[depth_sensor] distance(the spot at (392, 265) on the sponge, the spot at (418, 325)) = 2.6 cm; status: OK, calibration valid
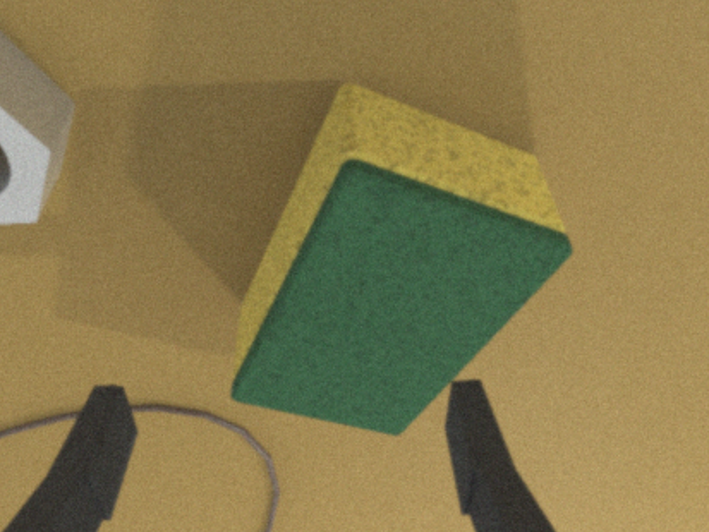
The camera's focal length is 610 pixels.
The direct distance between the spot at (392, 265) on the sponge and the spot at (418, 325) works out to 2.6 cm.
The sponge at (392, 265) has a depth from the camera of 16.1 cm.
